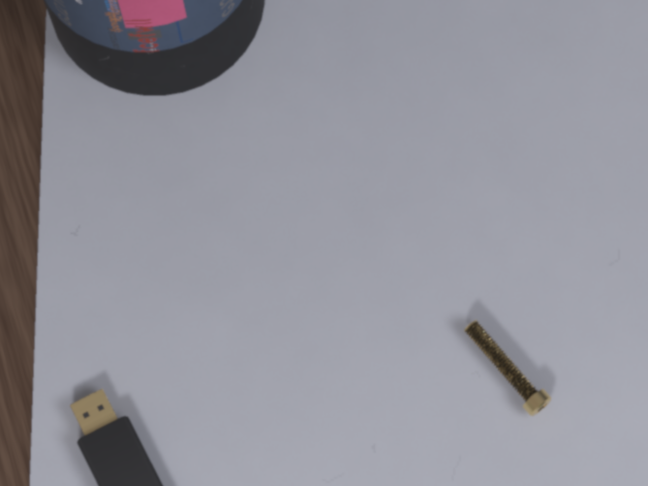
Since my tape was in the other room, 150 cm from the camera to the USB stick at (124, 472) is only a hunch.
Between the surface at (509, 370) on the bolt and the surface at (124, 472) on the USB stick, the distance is 13 cm.
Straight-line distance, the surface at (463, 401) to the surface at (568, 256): 6 cm.
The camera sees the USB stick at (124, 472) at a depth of 71 cm.
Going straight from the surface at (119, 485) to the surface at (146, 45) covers 14 cm.
